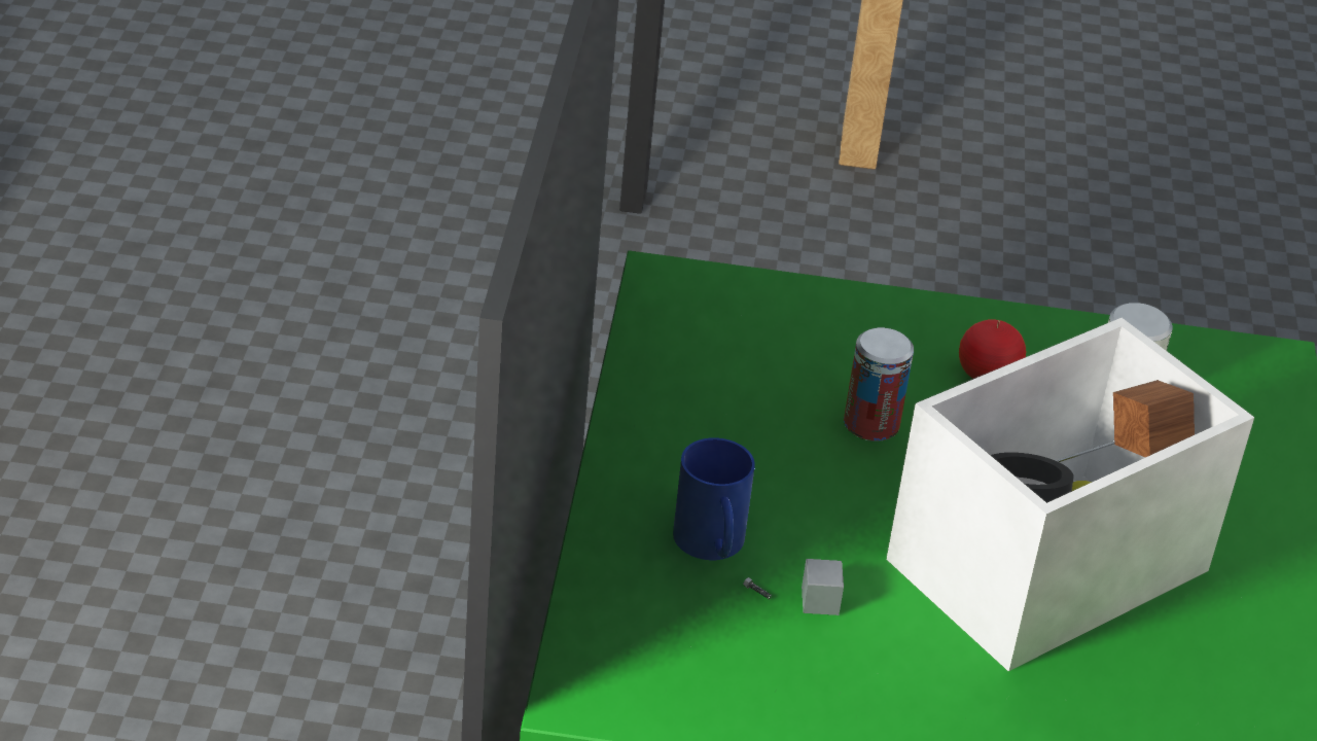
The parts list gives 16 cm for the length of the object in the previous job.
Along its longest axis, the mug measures 13 cm.
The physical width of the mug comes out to 8 cm.
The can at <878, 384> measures 6 cm across.
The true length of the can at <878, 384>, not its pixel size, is 13 cm.
